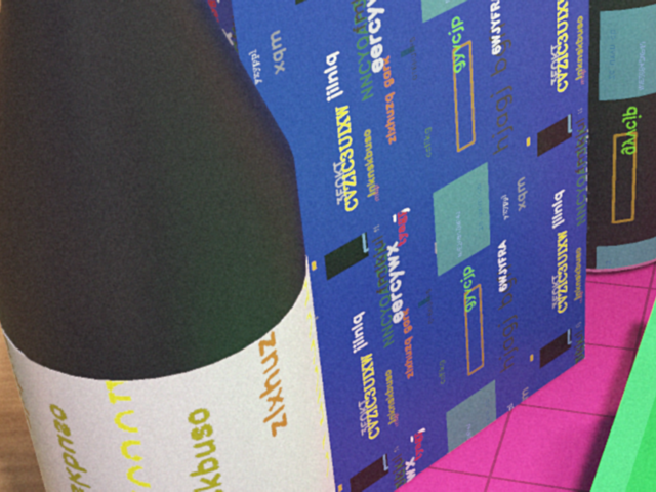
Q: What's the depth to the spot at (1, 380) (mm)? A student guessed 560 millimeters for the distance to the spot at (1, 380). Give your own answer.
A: 454 millimeters.
